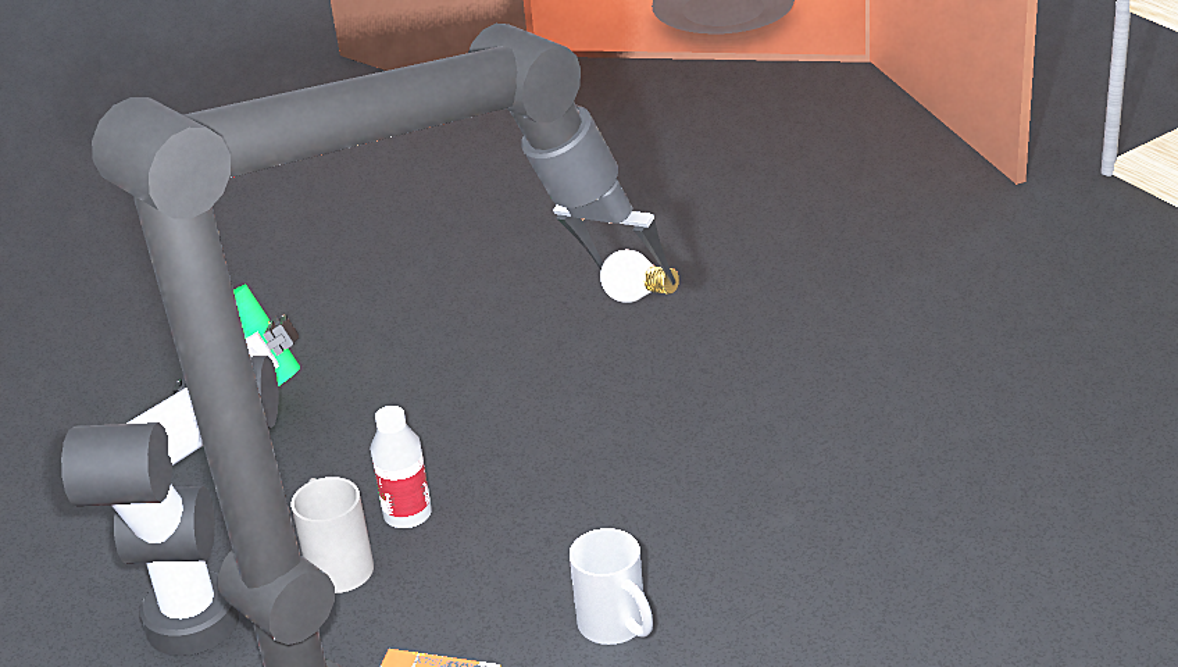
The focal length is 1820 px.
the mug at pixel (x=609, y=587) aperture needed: 0.06 m
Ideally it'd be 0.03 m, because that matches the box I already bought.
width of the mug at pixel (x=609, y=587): 0.06 m
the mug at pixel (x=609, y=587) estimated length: 0.11 m
